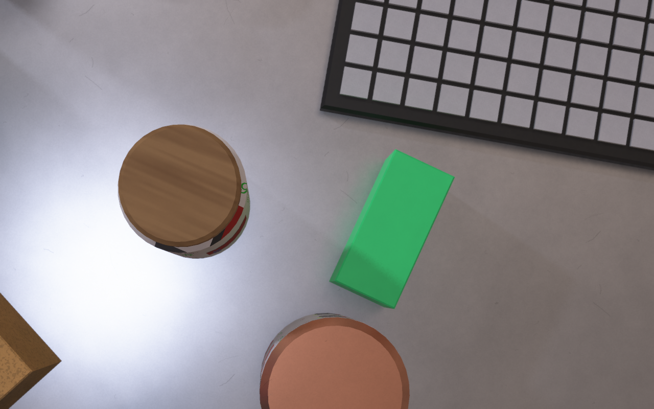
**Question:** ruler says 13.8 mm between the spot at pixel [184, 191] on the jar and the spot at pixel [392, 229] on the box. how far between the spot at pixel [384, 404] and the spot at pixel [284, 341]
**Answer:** 5.8 cm

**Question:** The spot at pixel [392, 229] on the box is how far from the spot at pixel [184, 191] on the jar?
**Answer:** 13.8 mm can't be right. It looks like about 13.8 cm.

